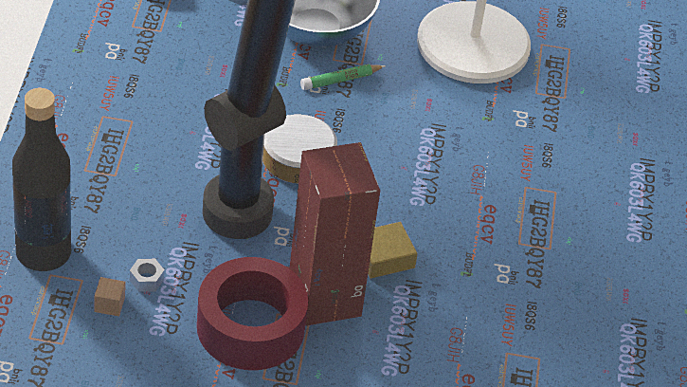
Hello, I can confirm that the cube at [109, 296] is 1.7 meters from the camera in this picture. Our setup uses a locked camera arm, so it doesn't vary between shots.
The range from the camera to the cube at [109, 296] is 1.7 meters.
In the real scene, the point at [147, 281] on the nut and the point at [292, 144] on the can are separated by 0.2 meters, point to point.
